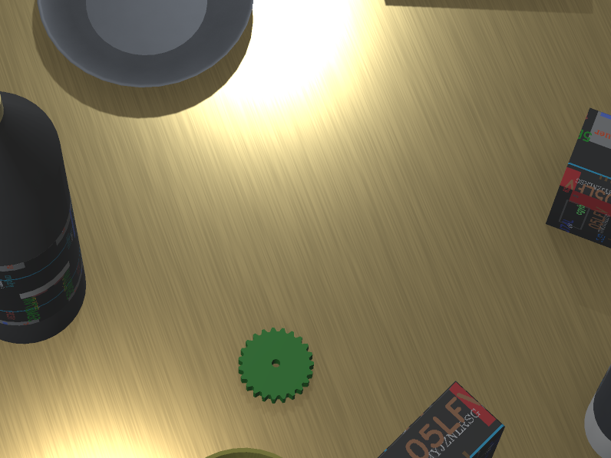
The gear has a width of 0.05 m.
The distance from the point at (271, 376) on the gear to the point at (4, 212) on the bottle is 0.28 m.
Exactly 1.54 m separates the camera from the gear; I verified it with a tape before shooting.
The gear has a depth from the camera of 1.54 m.
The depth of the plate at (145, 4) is 1.67 m.
